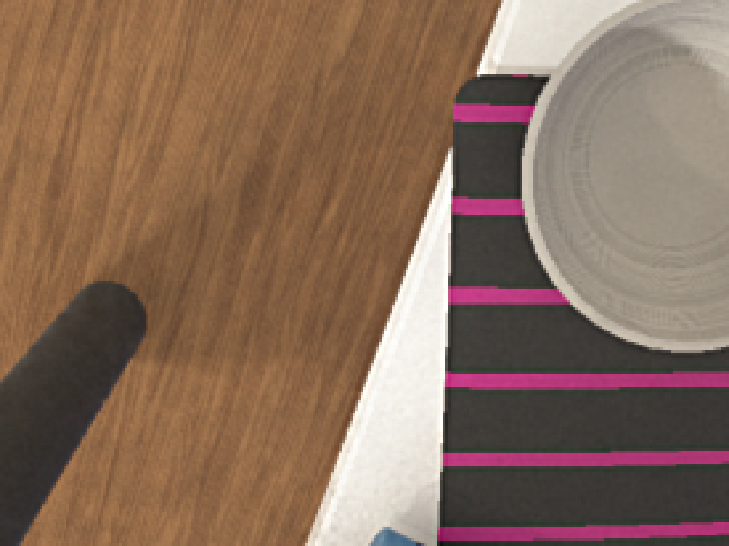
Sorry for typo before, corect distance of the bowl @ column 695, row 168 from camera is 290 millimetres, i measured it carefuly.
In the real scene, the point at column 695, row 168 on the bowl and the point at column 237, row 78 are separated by 759 millimetres, point to point.
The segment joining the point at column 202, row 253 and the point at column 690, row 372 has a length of 785 millimetres.
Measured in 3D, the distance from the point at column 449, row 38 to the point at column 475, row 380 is 722 millimetres.
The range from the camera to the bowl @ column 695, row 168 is 290 millimetres.
